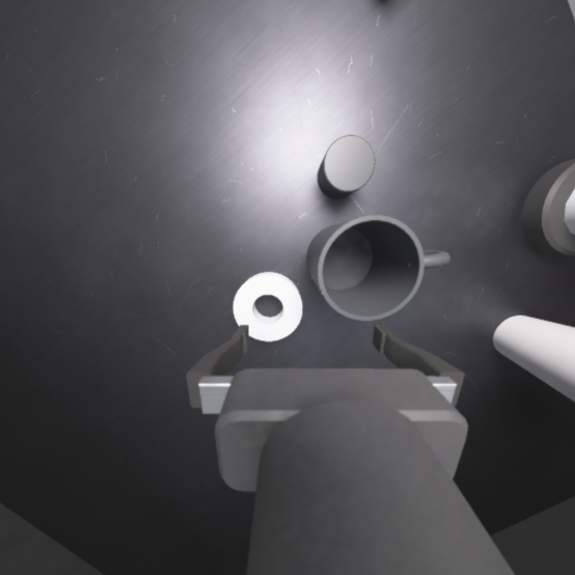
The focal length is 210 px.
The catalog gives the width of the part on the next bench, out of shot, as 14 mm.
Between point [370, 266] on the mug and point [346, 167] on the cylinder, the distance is 97 mm.
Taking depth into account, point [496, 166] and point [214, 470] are 474 mm apart.
